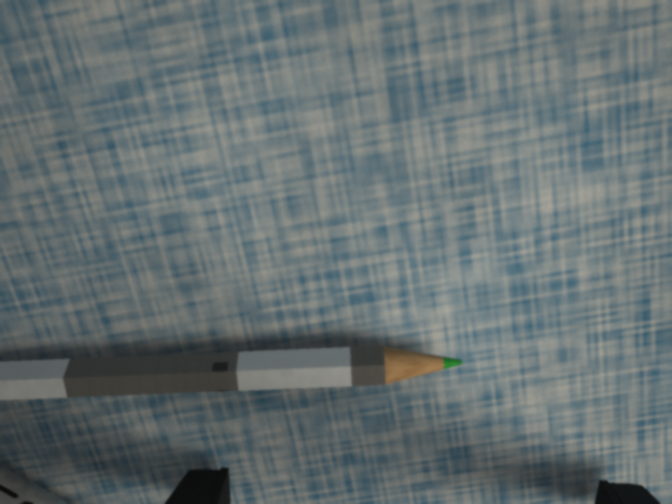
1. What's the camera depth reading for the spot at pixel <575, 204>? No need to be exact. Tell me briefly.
The z-distance from the camera to the spot at pixel <575, 204> is 11 cm.
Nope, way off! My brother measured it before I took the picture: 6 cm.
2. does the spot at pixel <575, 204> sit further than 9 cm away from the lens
No
